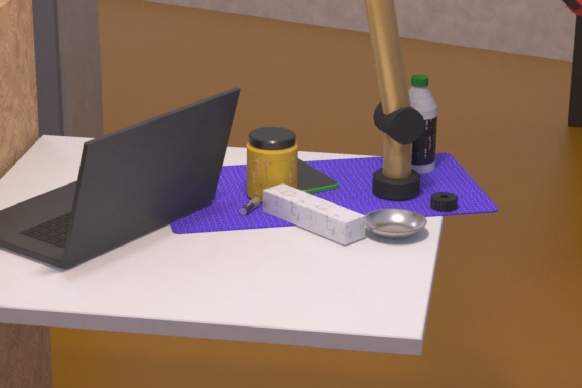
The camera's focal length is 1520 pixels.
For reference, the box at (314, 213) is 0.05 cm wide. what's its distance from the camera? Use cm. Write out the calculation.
0.05 cm can't be right, so I'll go by the picture.
Physical size ≈ 5.5 cm
Edge pixels: (307, 229), (319, 198)
Apparent size = √((319 − 307)² + (229 − 198)²) = 33 px
Distance = focal length × physical size / apparent size = 1520 × 5.5 / 33 = 253.3 cm
